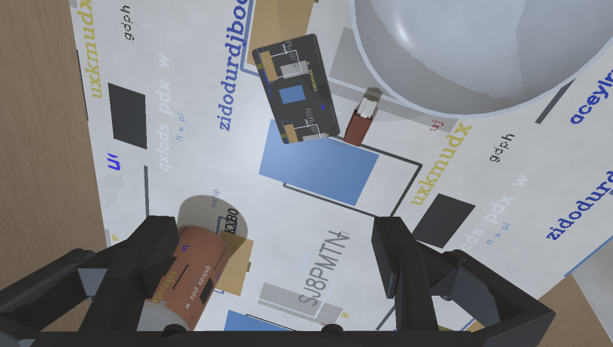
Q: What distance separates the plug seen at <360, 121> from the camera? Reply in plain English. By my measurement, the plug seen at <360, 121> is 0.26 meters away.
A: The stated value is 0.26 meters.
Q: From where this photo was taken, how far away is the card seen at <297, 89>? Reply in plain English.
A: The depth is 0.266 meters.
